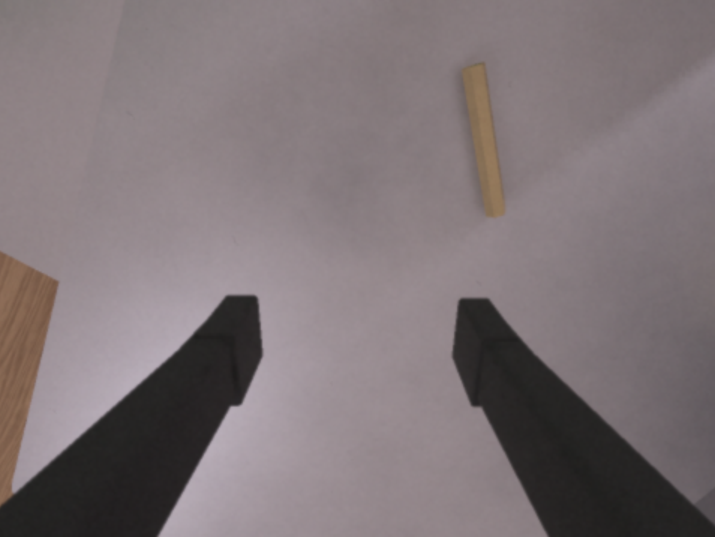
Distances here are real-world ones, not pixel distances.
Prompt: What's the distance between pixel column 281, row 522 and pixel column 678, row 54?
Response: 35.4 cm

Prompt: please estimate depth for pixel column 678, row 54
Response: 15.8 cm

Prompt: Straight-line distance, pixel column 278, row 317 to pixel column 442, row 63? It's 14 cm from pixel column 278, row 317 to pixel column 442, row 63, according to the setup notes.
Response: 14 cm

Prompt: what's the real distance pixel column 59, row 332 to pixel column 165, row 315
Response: 5.5 cm

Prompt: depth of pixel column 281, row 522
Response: 26.6 cm

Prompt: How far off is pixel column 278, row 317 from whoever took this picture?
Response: 19.9 cm

